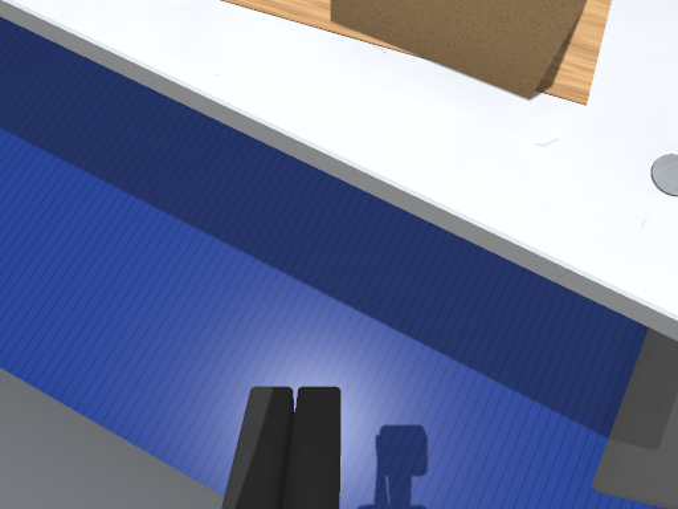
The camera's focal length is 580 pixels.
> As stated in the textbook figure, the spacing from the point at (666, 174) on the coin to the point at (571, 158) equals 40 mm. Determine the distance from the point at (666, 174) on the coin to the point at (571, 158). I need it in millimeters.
40 mm
